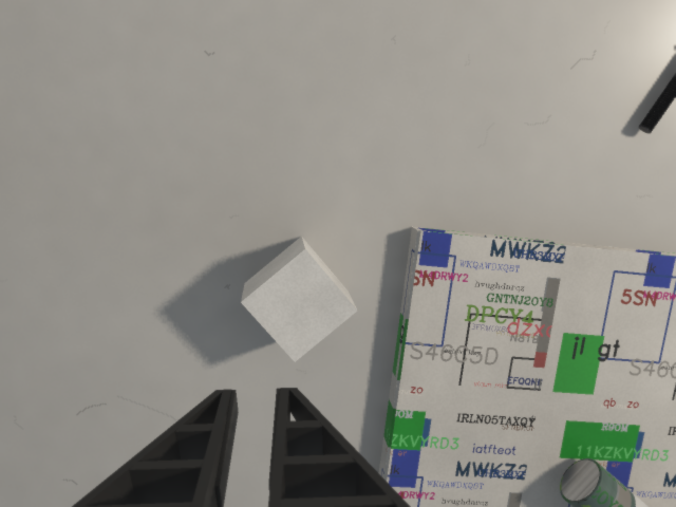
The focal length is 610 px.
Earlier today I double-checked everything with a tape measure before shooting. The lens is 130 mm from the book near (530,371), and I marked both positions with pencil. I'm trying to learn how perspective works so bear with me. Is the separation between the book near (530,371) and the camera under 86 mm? nope
